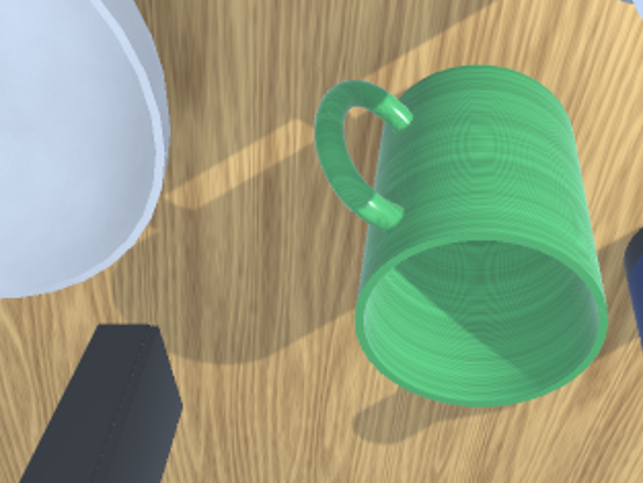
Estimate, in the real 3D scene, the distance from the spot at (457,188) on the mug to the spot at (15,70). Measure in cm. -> Around 19.5 cm
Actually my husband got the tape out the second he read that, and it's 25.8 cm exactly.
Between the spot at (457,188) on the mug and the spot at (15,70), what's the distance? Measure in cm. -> 25.8 cm
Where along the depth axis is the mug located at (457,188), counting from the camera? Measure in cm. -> Around 33.6 cm
